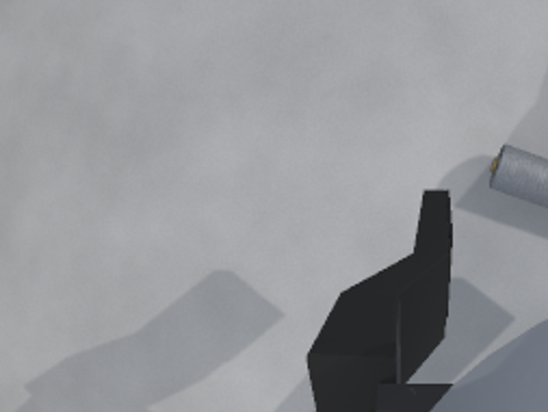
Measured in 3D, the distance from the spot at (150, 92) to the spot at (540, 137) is 13.6 cm.
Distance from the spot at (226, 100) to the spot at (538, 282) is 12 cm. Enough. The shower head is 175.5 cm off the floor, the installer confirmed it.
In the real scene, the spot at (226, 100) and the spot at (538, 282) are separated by 12 cm, point to point.
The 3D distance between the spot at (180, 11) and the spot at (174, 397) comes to 13.9 cm.
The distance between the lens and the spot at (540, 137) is 15.3 cm.
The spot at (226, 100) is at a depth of 18.3 cm.
